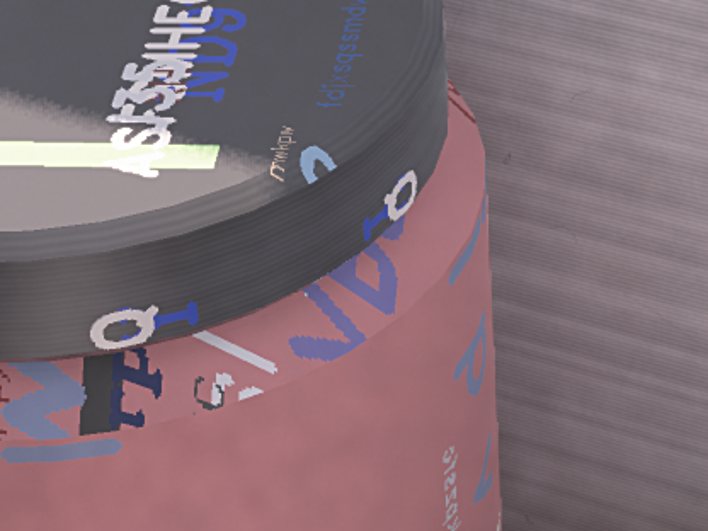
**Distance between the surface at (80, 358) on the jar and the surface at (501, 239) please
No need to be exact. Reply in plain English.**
About 0.08 m, straight-line.

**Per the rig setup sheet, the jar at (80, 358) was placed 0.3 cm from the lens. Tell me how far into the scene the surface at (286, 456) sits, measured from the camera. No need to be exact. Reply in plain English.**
0.31 m from the camera.

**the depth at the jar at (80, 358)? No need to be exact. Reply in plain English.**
Roughly 0.3 m. The 0.3 cm figure must have the wrong number or unit.

